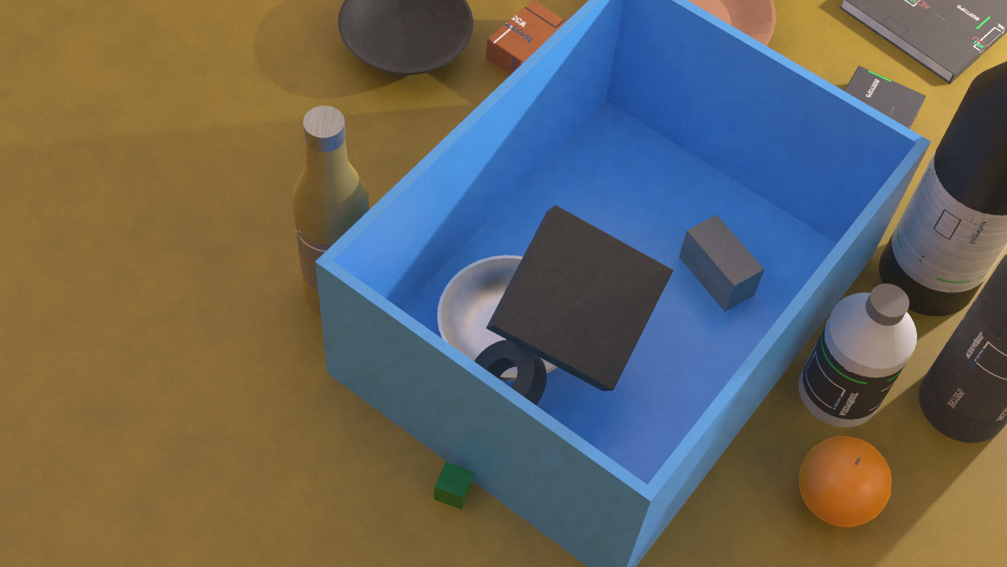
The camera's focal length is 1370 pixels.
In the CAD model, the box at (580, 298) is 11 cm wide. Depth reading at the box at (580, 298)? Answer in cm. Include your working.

Real size ≈ 11.0 cm (as stated)
Opposite edges: (519, 265), (642, 331)
Apparent size = √((642 - 519)² + (331 - 265)²) = 140 px
Distance from the camera = focal length × real size / apparent size = 1370 × 11.0 / 140 = 107.6 cm
